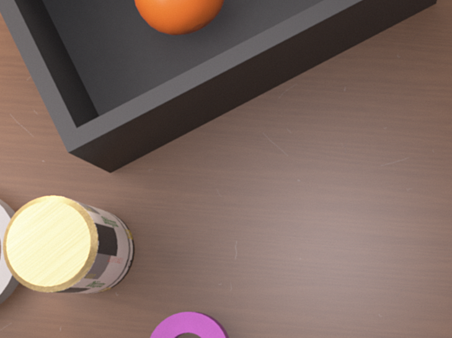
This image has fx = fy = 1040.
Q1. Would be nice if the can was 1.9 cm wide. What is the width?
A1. 6.4 cm

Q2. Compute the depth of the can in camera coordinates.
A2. 70.8 cm

